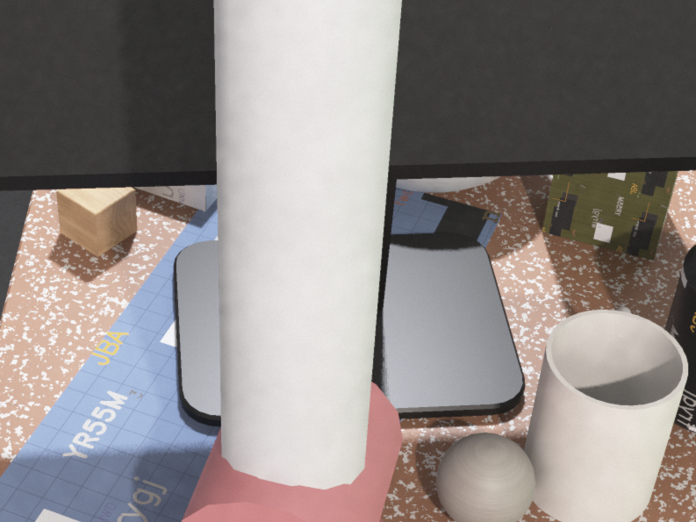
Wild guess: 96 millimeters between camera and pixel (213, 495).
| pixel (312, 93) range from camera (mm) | 553 |
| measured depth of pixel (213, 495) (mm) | 702 |
